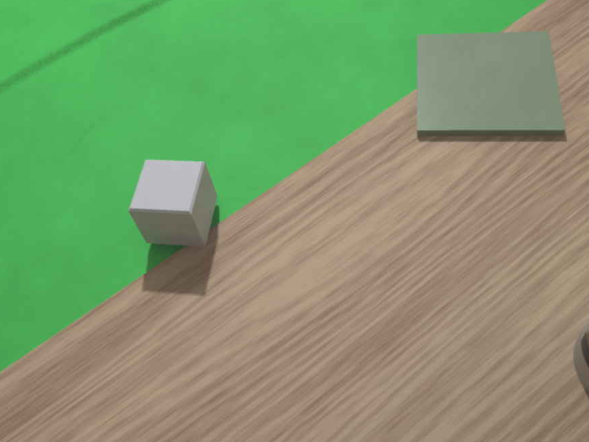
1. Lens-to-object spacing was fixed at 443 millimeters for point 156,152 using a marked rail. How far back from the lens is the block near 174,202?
The depth is 368 millimeters.
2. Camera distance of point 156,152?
Depth: 443 millimeters.
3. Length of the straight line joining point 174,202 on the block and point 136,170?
Straight line: 81 millimeters.
